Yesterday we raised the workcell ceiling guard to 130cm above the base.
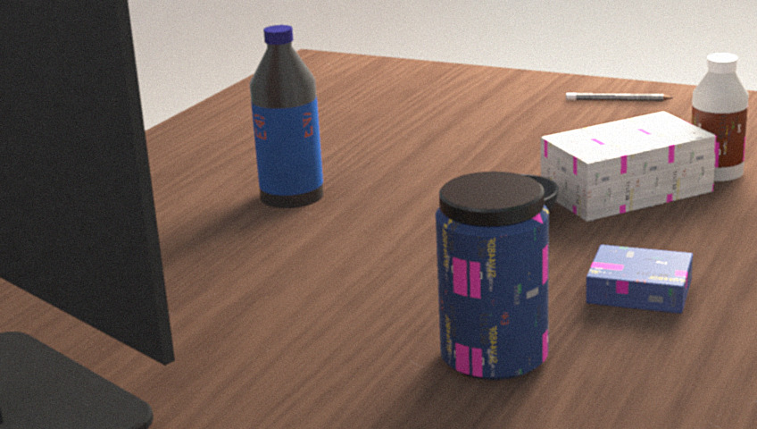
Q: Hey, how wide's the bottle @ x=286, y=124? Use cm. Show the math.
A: Depth ≈ 132.2 cm
Edges: (252, 119), (317, 114)
Size in pixels = √((317 - 252)² + (119 - 114)²) = 65 px
Focal length ≈ 1270 px
True size = depth × size in pixels / focal length = 132.2 × 65 / 1270 = 6.8 cm
